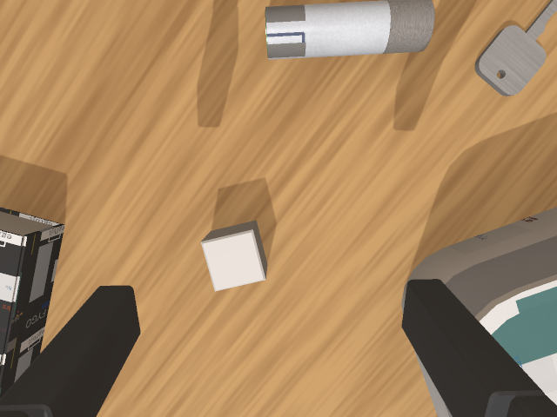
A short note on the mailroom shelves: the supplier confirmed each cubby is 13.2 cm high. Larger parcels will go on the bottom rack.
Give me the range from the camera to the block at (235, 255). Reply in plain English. Seen from the camera, the block at (235, 255) lies at a depth of 15.3 cm.
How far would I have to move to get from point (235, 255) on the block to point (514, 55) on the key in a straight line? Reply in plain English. Straight-line distance, point (235, 255) on the block to point (514, 55) on the key: 15.9 cm.
